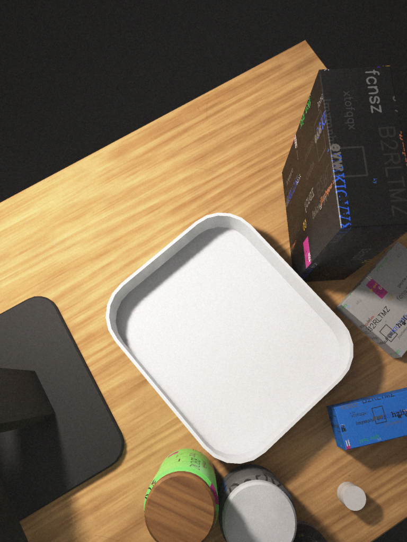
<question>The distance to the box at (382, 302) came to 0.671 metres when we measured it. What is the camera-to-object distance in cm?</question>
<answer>67.1 cm</answer>
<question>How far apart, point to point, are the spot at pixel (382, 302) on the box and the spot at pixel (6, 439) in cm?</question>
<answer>around 54.9 cm</answer>
